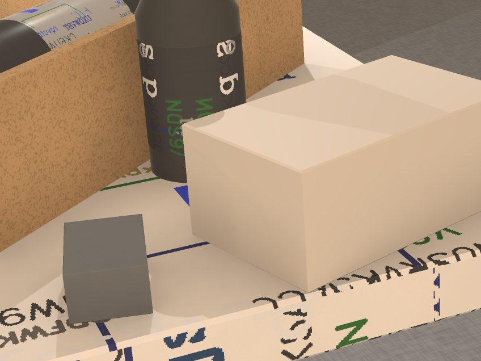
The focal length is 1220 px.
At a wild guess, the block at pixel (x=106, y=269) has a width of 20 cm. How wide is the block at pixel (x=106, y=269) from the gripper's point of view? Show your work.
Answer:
Depth ≈ 47.8 cm
Endpoints: (62, 273), (147, 264)
Apparent size = √((147 − 62)² + (273 − 264)²) = 85 px
True size = depth × apparent size / focal length = 47.8 × 85 / 1220 = 3.3 cm
